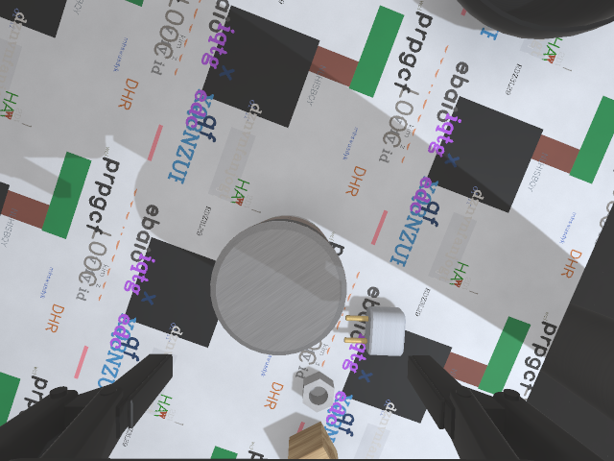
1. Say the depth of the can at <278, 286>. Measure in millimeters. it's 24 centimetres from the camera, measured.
240
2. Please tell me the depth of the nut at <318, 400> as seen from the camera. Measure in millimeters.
392
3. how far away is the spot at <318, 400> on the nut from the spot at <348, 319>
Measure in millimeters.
105
